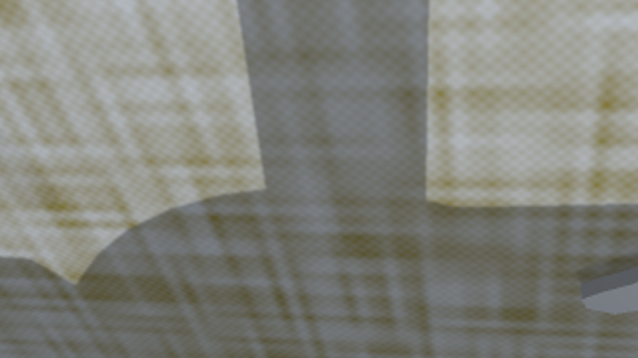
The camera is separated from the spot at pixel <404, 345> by 4.6 inches.
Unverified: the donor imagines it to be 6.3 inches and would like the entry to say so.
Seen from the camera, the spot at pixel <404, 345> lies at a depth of 4.6 inches.
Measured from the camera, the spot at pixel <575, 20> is 2.8 inches away.
